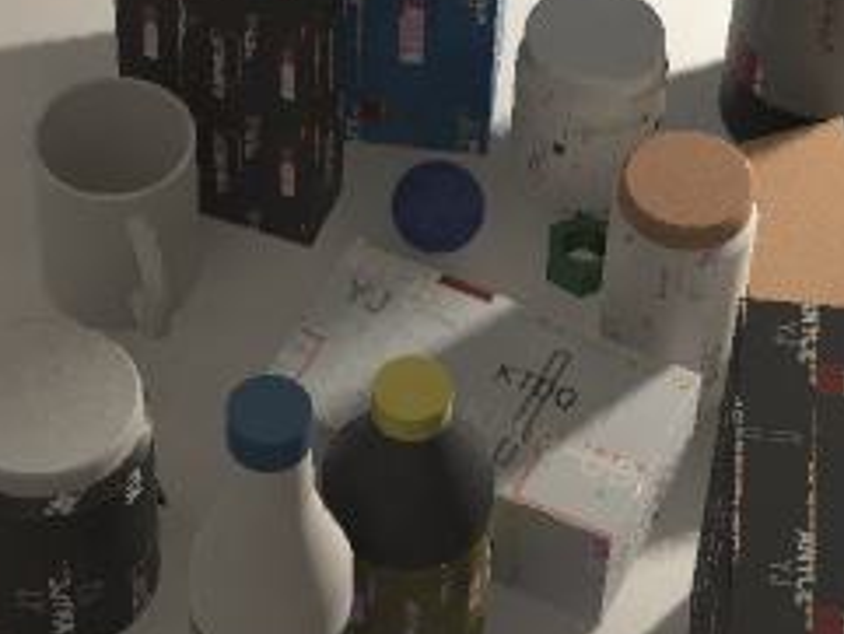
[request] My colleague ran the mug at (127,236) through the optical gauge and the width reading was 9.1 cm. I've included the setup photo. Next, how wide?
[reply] 9.1 cm
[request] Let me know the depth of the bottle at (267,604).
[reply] Approx. 151 cm
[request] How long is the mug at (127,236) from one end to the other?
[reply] Approx. 14.5 cm
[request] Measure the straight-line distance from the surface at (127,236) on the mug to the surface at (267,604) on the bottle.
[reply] Approx. 35.3 cm
